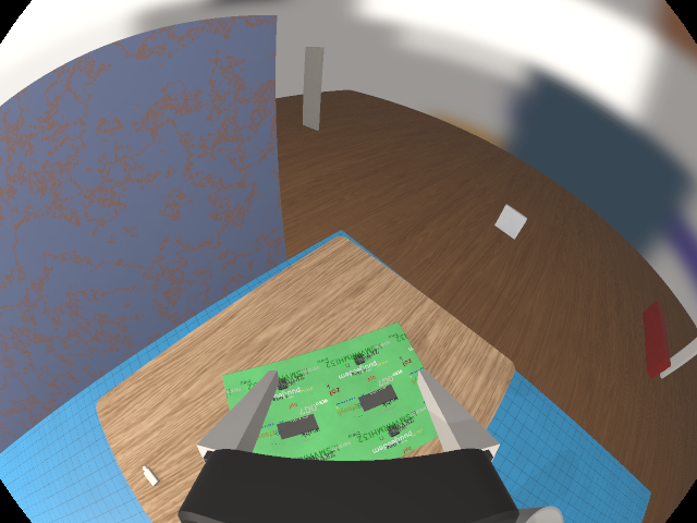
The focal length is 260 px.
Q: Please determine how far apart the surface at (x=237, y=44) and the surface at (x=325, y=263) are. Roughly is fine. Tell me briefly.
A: Around 18 inches.
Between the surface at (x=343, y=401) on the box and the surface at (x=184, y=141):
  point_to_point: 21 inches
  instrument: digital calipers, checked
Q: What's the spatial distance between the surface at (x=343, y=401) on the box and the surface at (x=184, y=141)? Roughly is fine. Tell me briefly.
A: 21 inches, going by the figure you gave.
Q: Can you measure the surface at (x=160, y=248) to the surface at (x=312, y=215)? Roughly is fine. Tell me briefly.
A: Straight line: 49 inches.
